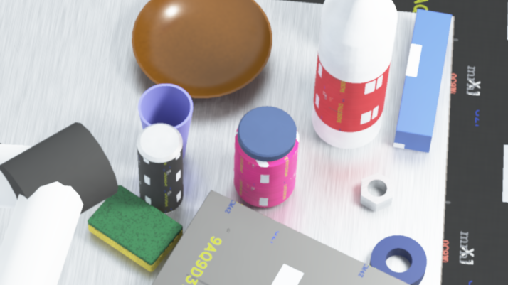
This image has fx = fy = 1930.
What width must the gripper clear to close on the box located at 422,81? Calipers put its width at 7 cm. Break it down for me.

Physical span = 7.0 cm (given)
No estimate is needed, so the answer is 7.0 cm.
